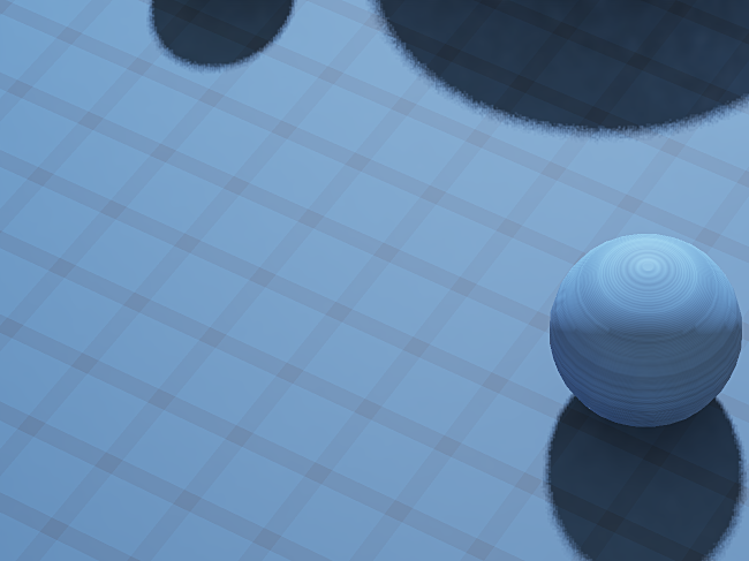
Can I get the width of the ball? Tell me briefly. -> Roughly 52mm.
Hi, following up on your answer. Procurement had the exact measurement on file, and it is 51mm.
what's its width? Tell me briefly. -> Based on your figure, 51mm.
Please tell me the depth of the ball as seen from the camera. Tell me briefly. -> The camera is 896mm from the ball.
